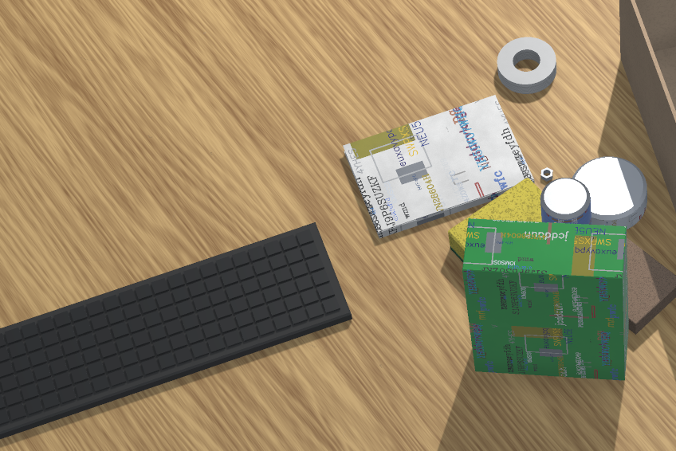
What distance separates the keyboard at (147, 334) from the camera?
approximately 8.7 feet
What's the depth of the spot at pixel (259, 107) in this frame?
approximately 9.3 feet
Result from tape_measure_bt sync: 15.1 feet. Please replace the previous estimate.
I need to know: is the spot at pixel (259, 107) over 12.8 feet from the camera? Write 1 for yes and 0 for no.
1
